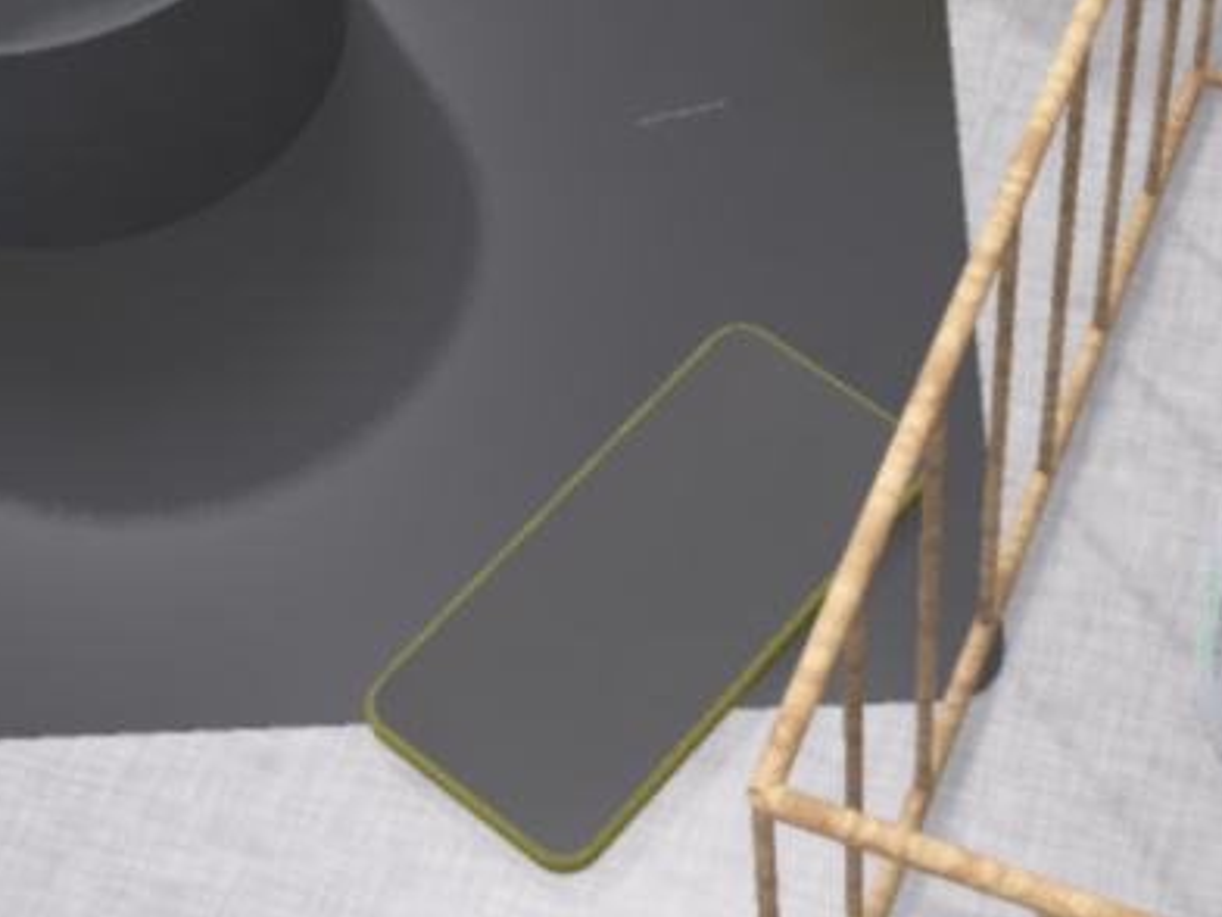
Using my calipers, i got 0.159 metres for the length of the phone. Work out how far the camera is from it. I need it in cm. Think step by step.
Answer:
True size ≈ 15.9 cm (your figure)
Opposite edges: (459, 802), (834, 381)
Size in pixels = sqrt((834 - 459)^2 + (802 - 381)^2) = 564 px
Focal length ≈ 3100 px
Distance from the camera = focal length * true size / size in pixels = 3100 * 15.9 / 564 = 87.4 cm
